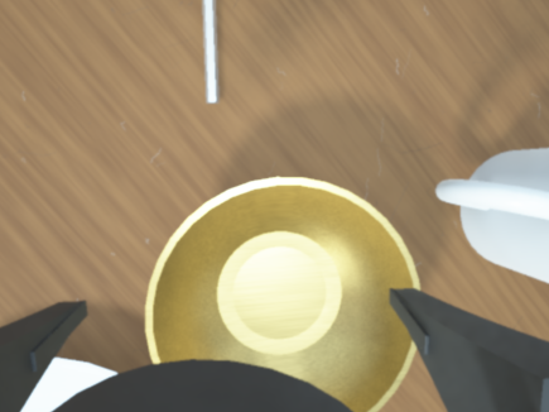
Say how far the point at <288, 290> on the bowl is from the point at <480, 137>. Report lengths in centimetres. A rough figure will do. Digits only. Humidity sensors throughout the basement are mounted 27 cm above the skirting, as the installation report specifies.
14
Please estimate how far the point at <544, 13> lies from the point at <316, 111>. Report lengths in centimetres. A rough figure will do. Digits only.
14
